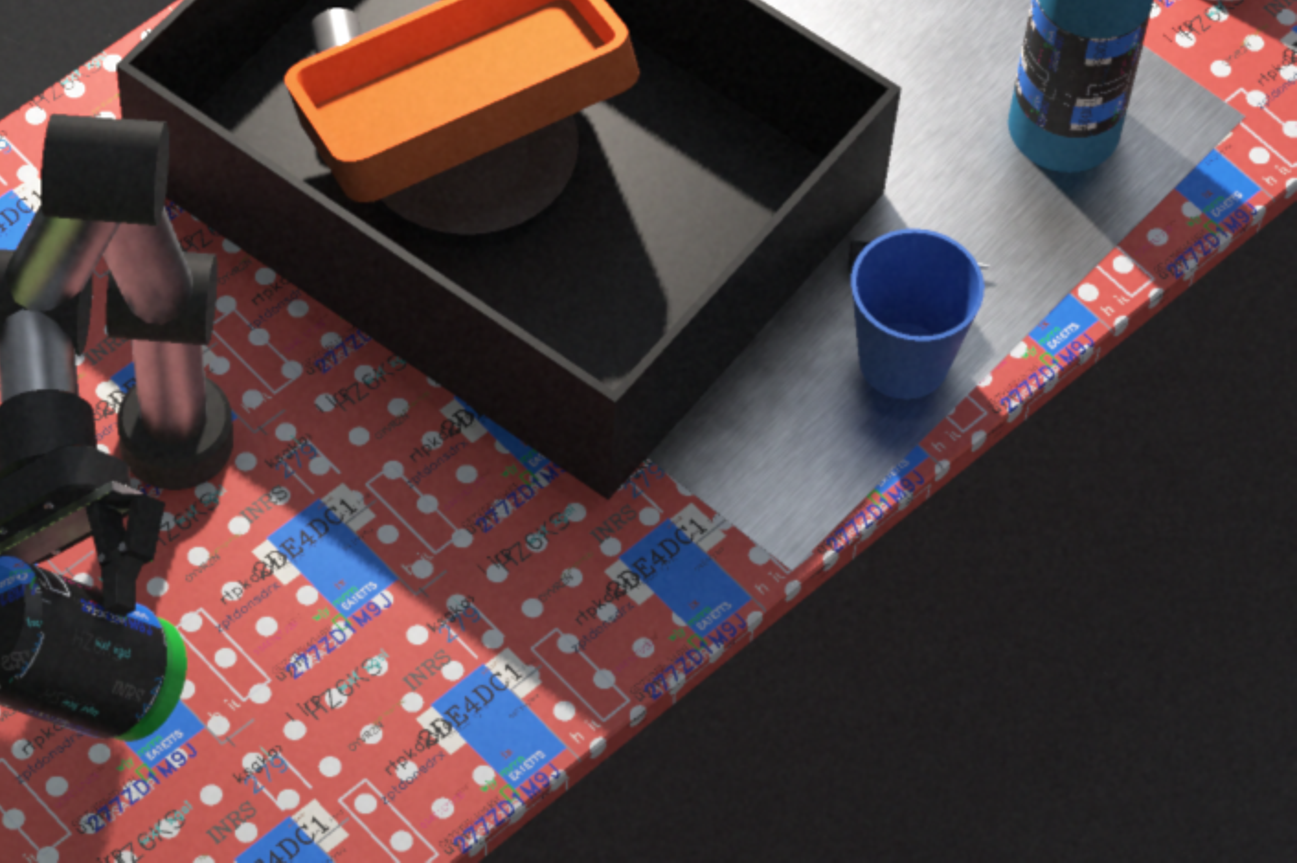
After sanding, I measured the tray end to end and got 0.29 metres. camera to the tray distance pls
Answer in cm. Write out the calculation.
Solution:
True size ~ 29.0 cm (given)
Edges: (312, 142), (612, 11)
Size in pixels = sqrt((612 - 312)**2 + (142 - 11)**2) = 327 px
Focal length ~ 4190 px
Depth = focal length * true size / size in pixels = 4190 * 29.0 / 327 = 371.6 cm
